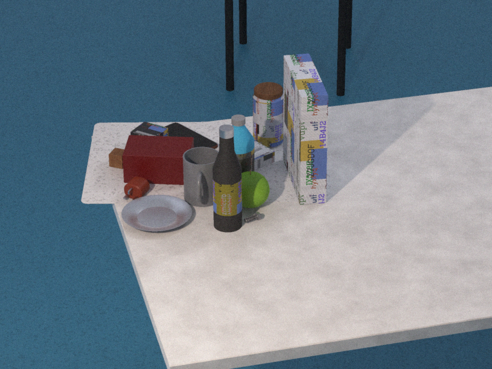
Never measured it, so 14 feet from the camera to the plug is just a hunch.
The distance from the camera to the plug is 10.8 feet.
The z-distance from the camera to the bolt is 10.6 feet.
